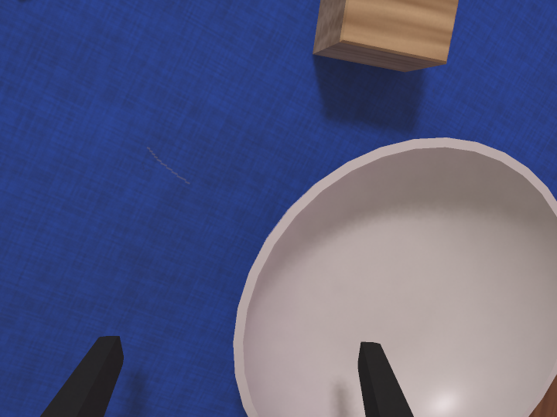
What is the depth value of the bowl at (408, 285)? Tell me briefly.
Looks like 17.9 centimetres.
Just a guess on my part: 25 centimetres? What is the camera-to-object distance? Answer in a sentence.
I'd estimate 17.9 centimetres.
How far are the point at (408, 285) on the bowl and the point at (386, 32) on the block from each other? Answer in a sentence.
They're about 9.9 centimetres apart.
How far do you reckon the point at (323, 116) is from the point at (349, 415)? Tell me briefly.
Just about 11.7 centimetres.
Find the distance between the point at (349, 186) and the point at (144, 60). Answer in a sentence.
The distance is about 8 centimetres.
